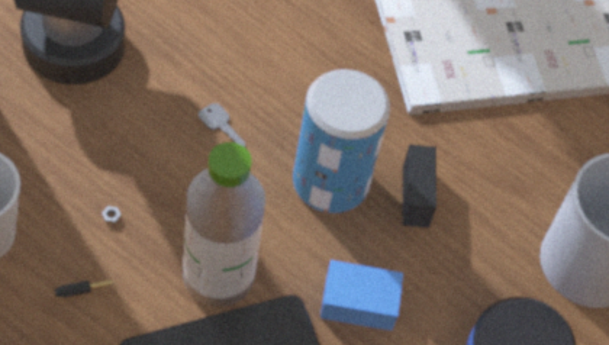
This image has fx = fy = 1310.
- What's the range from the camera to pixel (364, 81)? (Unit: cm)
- 104 centimeters
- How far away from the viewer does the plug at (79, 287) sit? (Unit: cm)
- 104.4 centimeters
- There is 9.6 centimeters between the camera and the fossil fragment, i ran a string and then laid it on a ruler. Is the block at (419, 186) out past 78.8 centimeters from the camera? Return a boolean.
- True
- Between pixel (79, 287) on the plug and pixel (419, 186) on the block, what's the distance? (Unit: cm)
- 28.8 centimeters
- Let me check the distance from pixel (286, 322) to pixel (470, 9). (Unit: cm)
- 37.3 centimeters
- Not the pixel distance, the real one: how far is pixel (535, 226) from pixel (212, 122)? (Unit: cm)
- 29.5 centimeters
